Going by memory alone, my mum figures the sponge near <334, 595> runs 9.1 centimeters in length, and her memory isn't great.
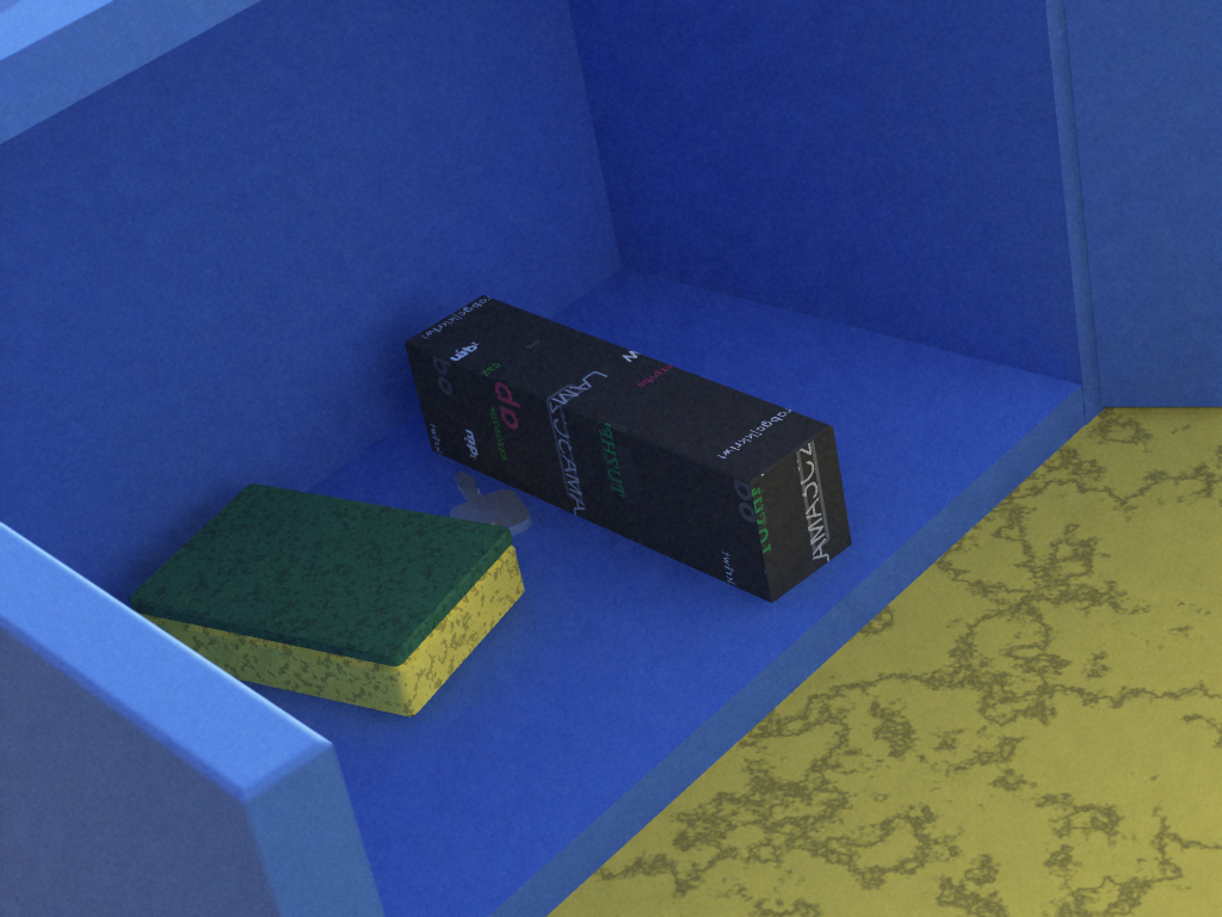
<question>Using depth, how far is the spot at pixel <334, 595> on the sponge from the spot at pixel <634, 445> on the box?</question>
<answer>11 centimeters.</answer>
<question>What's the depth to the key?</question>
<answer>91.7 centimeters.</answer>
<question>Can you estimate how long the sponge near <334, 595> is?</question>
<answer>11.7 centimeters.</answer>
